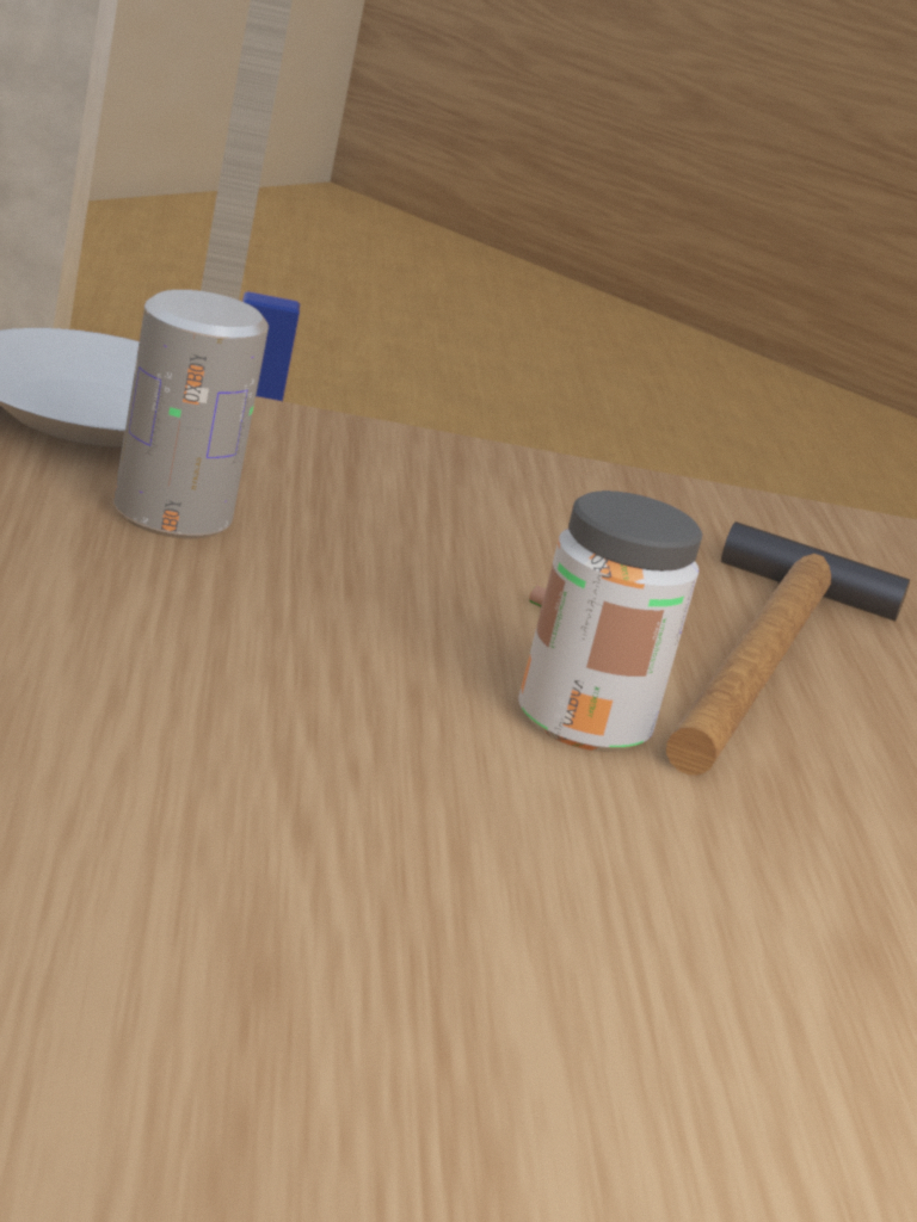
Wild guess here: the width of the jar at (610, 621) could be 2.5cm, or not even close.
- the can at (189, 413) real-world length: 13.3cm
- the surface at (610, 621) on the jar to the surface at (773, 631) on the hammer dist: 18.2cm
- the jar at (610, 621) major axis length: 12.5cm
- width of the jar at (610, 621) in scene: 6.7cm
